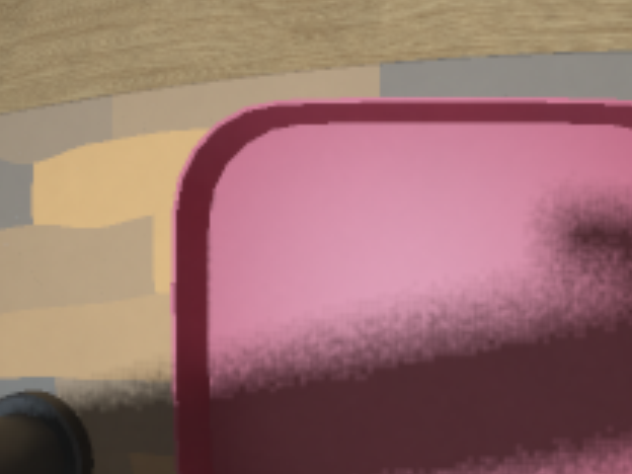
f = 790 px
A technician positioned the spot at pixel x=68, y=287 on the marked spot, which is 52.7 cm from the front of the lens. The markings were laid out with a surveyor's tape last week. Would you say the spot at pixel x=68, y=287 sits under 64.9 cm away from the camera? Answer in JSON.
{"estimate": true}
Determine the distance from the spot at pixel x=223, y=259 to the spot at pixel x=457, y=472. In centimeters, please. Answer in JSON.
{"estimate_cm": 19.7}
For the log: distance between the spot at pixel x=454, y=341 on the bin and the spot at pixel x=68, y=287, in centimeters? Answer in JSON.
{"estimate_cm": 26.2}
